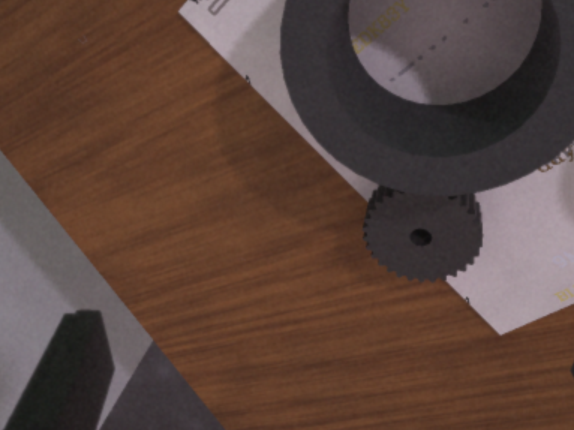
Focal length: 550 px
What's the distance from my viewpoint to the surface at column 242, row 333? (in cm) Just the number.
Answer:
36.6
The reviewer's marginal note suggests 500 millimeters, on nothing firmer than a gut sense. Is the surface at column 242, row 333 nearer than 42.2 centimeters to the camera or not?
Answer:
yes
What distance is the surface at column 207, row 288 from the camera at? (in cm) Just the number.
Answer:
35.1
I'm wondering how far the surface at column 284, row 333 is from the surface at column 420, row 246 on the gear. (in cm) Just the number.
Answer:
12.6
